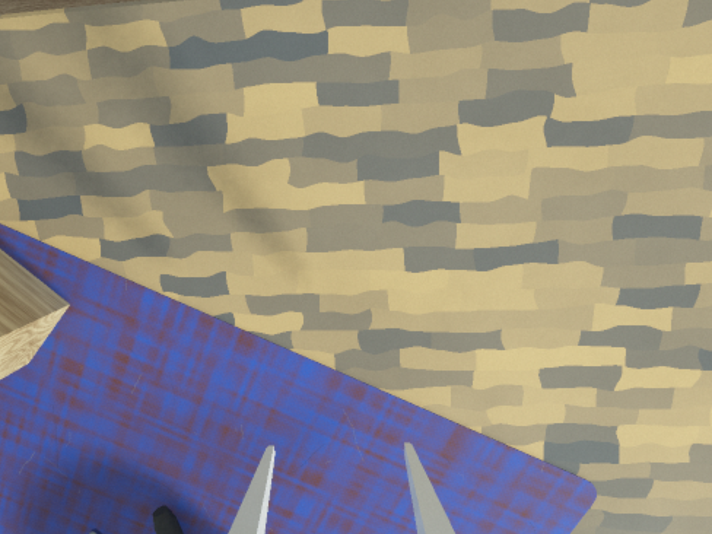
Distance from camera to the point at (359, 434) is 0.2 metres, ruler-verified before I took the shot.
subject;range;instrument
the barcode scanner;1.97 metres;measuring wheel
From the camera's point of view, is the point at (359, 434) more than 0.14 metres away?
yes
